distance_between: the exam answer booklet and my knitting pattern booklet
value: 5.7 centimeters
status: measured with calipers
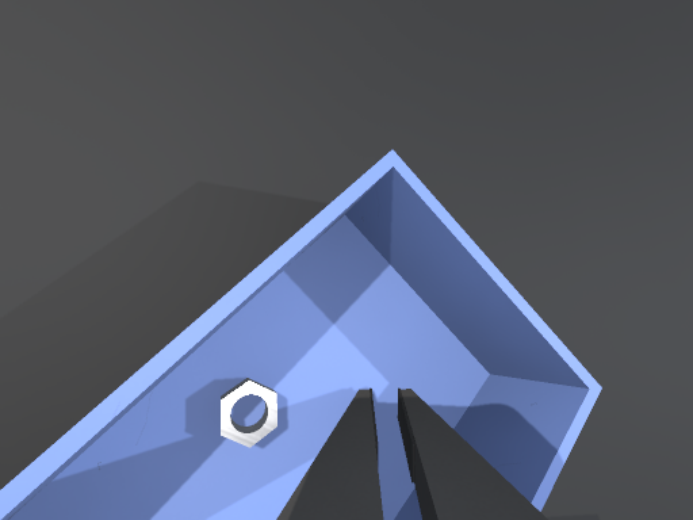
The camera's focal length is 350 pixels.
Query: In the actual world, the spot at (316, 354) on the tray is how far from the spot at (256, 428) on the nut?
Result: 2.3 centimeters
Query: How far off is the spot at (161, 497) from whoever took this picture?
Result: Somewhere near 7.9 centimeters.
